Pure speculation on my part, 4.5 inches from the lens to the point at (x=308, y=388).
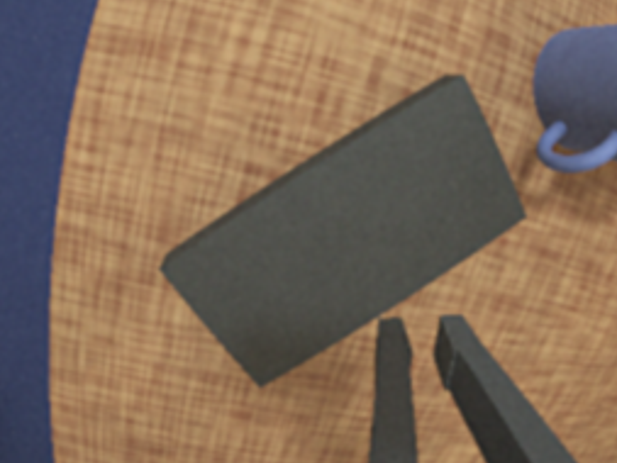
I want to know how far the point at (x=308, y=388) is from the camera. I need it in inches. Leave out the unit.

12.4

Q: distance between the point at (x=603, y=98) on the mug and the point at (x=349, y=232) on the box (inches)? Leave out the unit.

6.5

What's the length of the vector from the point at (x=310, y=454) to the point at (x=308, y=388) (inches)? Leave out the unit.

2.7

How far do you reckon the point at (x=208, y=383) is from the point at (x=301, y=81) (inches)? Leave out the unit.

8.3

